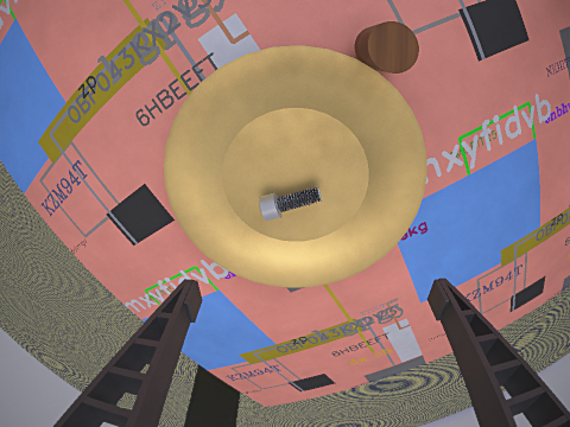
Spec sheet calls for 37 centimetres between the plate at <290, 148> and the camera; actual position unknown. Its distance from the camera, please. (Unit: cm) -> Somewhere near 19.4 centimetres.
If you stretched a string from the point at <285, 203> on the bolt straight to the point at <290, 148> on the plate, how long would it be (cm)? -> Approximately 3.7 centimetres.
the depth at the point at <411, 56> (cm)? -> I'd say 13.2 centimetres.
